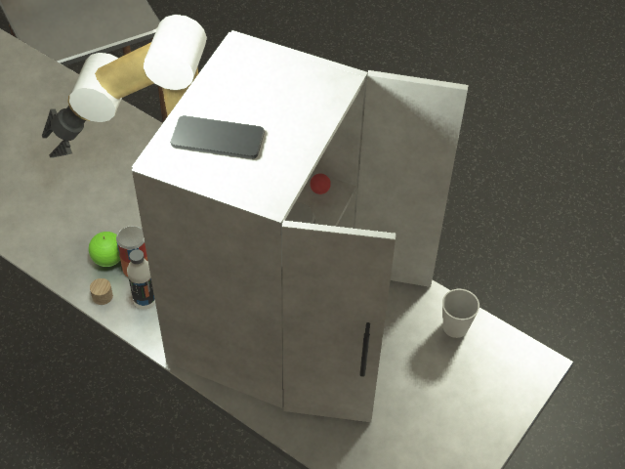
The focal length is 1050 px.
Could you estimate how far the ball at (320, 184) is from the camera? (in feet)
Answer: Around 7 feet.
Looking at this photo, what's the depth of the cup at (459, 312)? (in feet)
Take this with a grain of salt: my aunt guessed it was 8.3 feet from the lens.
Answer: Around 7.7 feet.
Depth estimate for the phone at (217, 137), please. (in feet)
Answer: Around 6 feet.
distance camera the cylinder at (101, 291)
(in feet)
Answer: Around 7.7 feet.
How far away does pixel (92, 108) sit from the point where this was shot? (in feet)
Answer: Around 7.2 feet.
